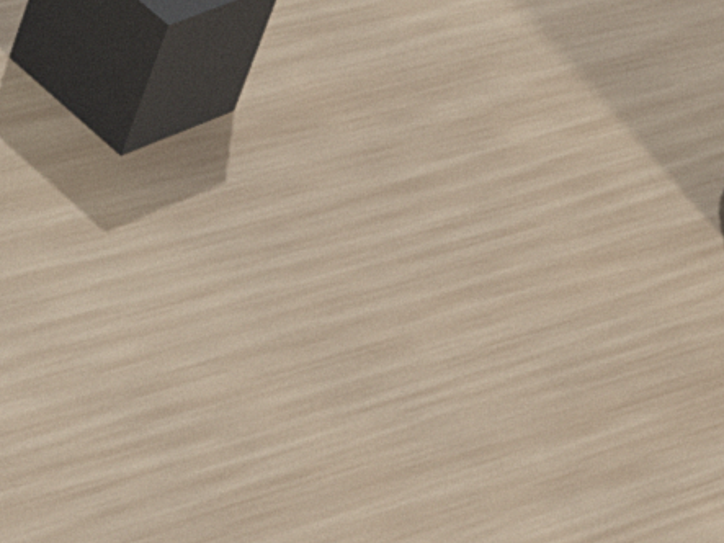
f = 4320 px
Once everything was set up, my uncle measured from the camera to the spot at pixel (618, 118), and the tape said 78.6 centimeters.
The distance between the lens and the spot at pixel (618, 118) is 78.6 centimeters.
